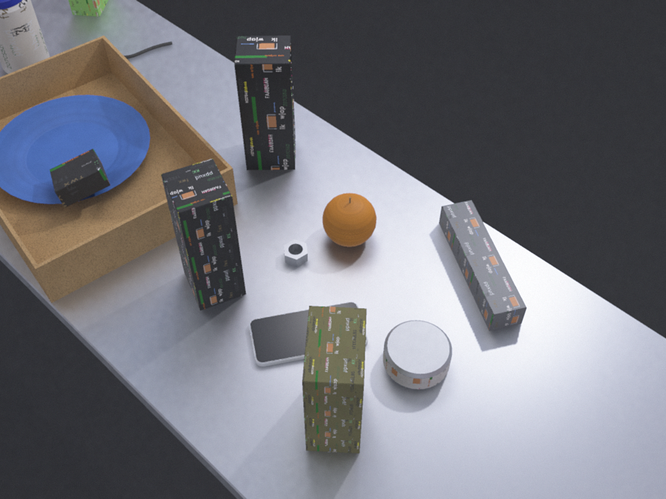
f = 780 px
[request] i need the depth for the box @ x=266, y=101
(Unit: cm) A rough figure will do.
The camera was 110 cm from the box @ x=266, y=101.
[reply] 110 cm
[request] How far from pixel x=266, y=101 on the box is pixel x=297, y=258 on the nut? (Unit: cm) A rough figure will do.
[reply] 23 cm
